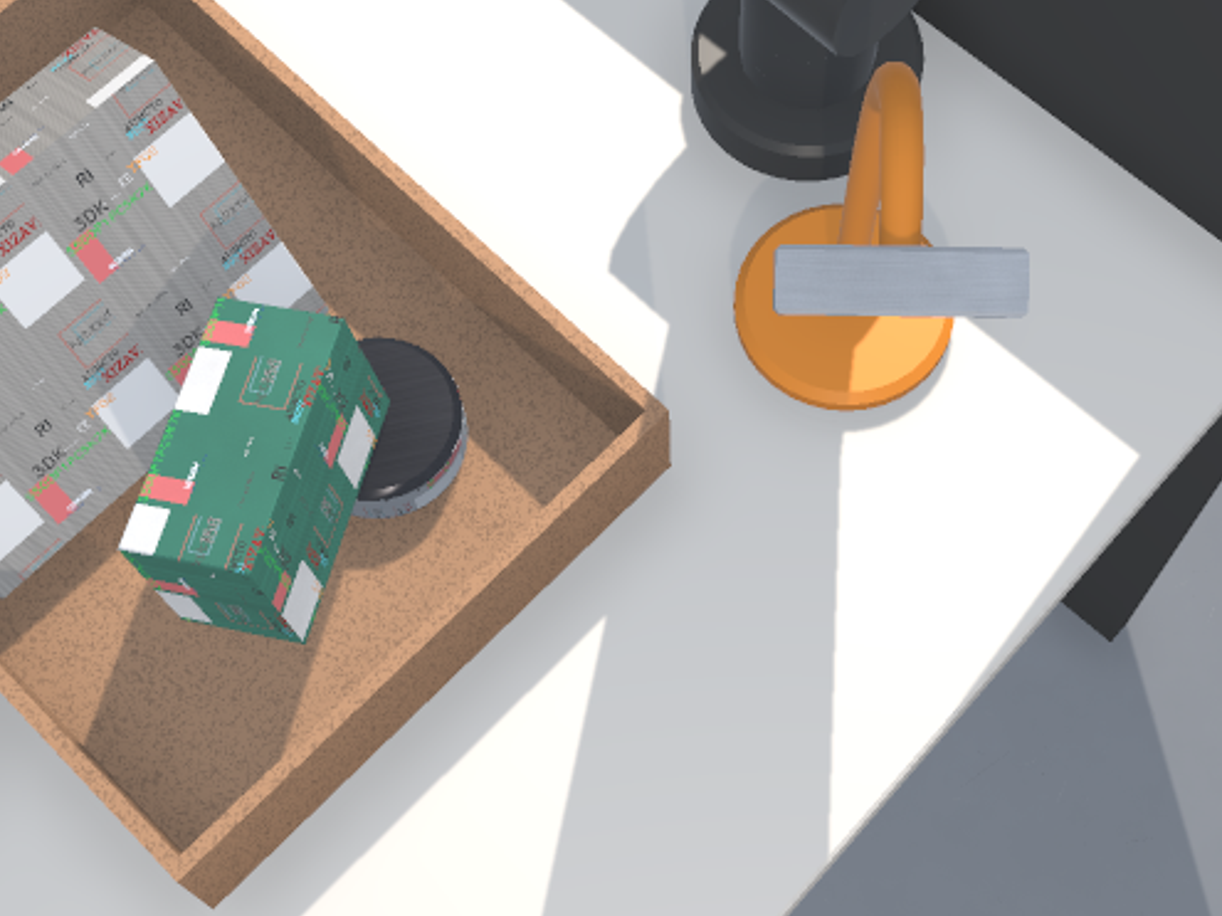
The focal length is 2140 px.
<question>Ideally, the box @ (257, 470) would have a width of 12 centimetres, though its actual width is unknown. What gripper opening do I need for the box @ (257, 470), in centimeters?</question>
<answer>9.6 centimetres</answer>
